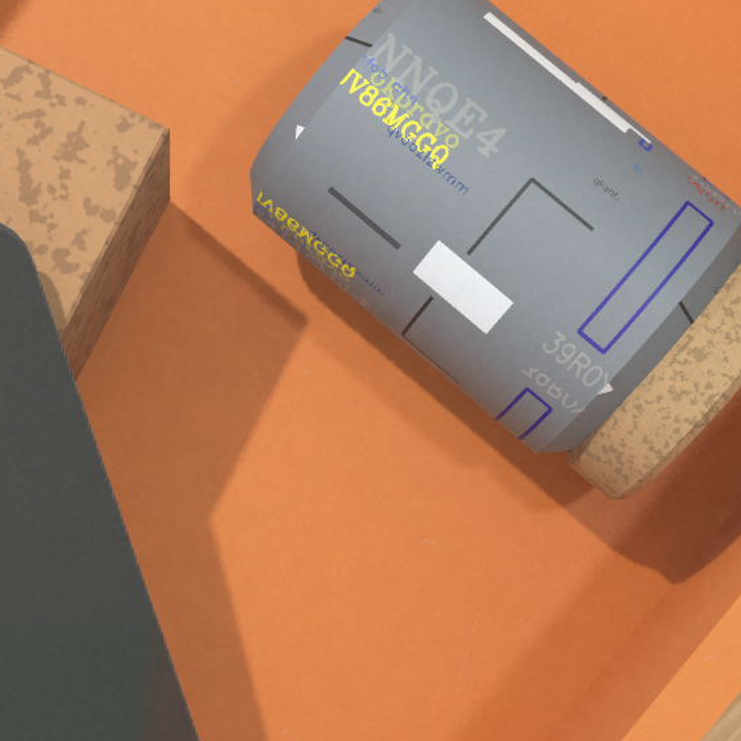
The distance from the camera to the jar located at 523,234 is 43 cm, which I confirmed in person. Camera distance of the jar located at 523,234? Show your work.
Depth ~ 43.0 cm (given)
No estimate is needed, so the answer is 43.0 cm.
